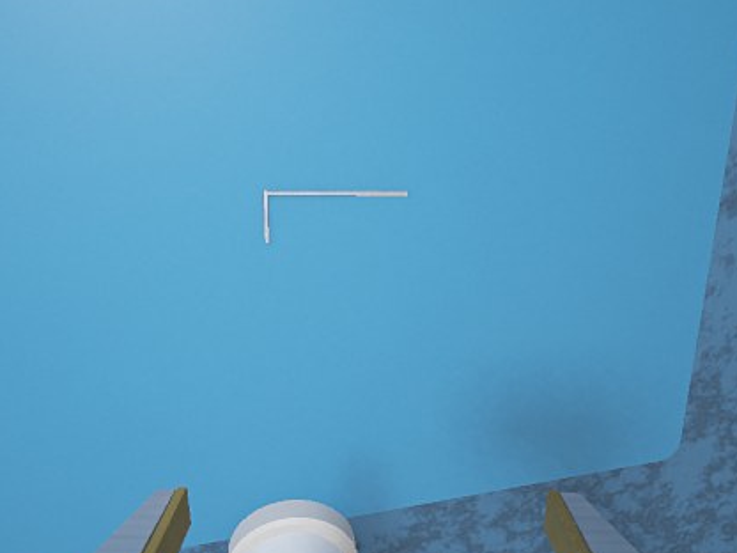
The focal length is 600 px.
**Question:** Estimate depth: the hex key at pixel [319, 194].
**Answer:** About 32.4 cm

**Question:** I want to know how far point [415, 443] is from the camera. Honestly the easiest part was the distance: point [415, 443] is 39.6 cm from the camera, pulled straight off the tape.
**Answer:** 39.6 cm

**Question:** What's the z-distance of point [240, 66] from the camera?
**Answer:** About 29.9 cm

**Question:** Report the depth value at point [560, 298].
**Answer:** About 37.5 cm

